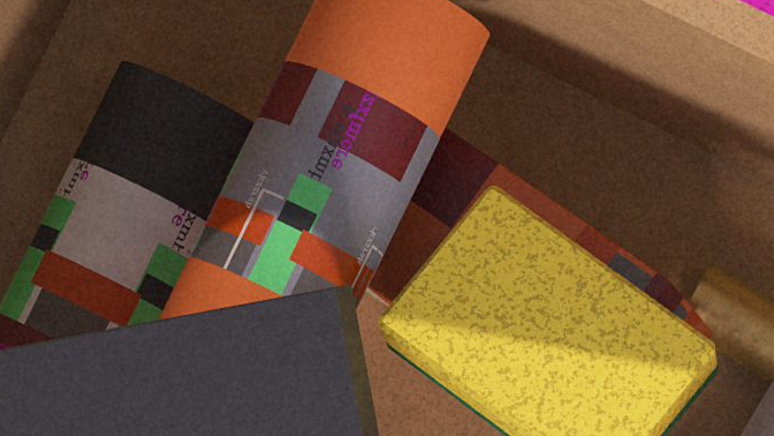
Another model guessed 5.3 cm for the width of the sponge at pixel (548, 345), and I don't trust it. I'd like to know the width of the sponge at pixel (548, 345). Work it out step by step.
Depth ≈ 113.9 cm
Edge pixels: (490, 422), (606, 267)
Size in pixels = √((606 − 490)² + (422 − 267)²) = 194 px
Focal length ≈ 3380 px
True size = depth × size in pixels / focal length = 113.9 × 194 / 3380 = 6.5 cm
